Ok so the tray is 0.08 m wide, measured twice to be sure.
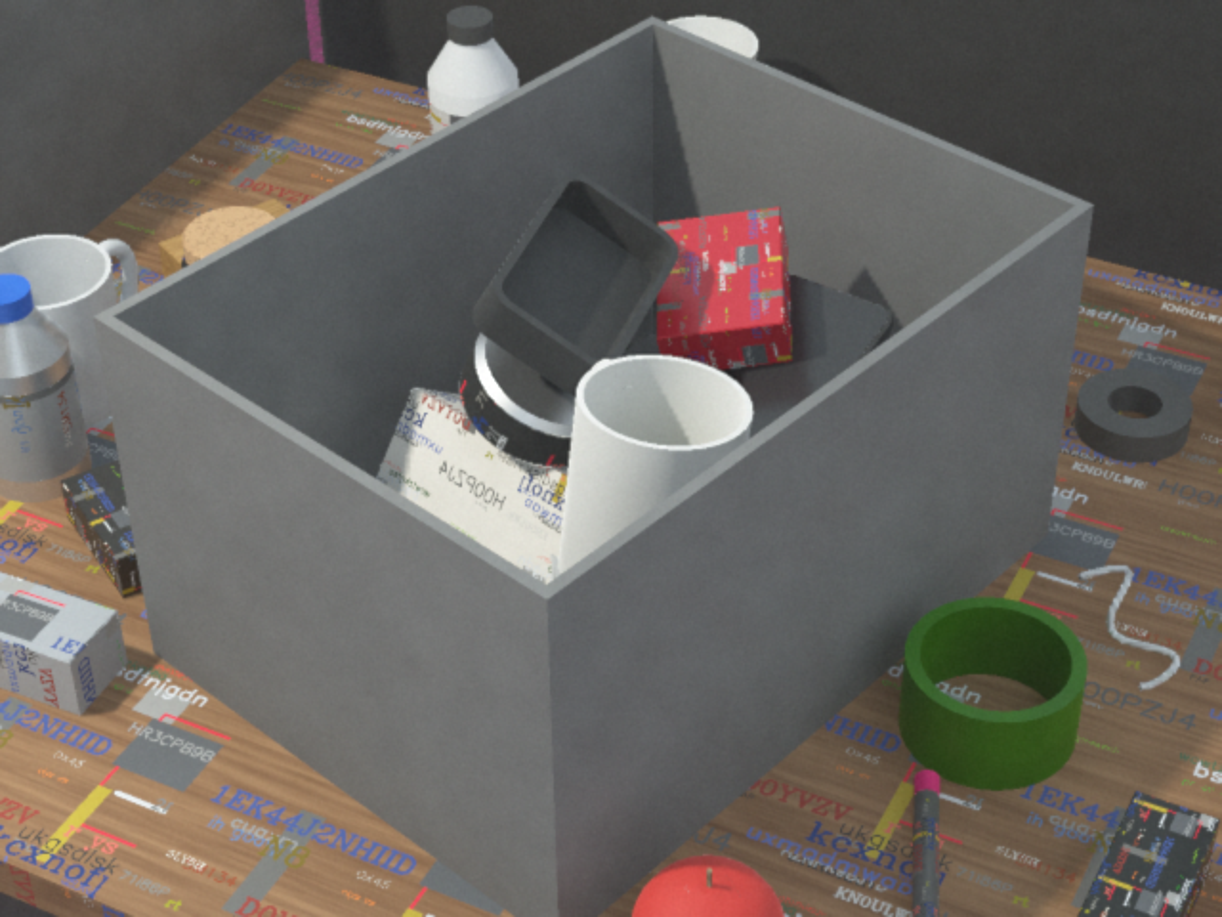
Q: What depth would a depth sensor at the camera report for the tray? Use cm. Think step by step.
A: True size = 8.0 cm (from the question)
Edges: (516, 243), (637, 326)
Apparent size = √((637 − 516)² + (326 − 243)²) = 147 px
Focal length ≈ 2360 px
Depth = focal length × true size ÷ apparent size = 2360 × 8.0 ÷ 147 = 128.4 cm
